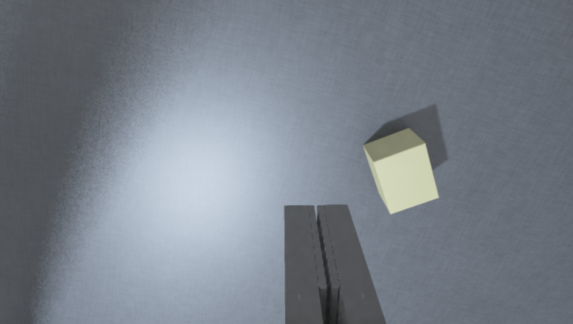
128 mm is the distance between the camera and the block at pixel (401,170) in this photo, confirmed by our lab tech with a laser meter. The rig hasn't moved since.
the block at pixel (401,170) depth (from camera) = 128 mm
